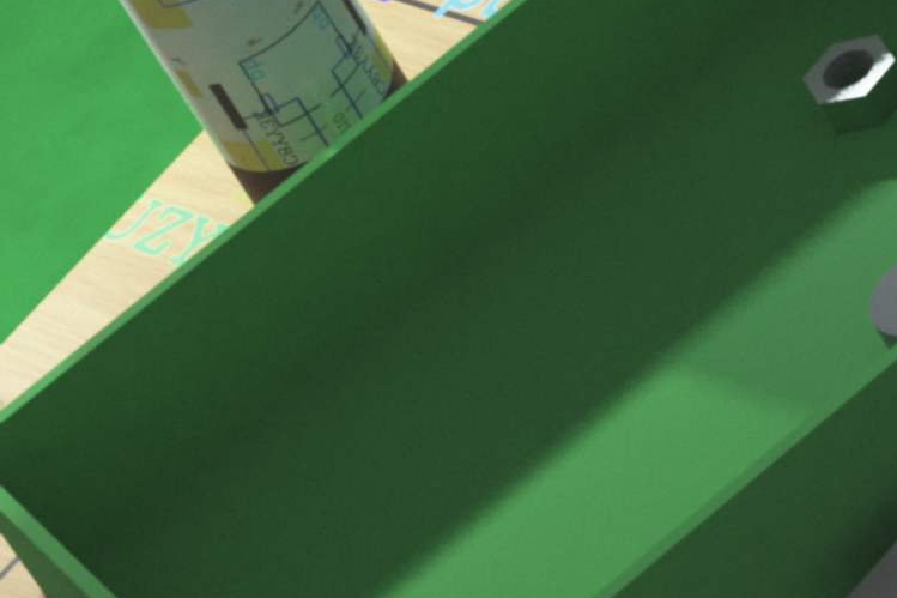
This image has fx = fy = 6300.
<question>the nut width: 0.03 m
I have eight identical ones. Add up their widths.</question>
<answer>0.24 m.</answer>
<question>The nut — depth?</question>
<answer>~2.19 m.</answer>
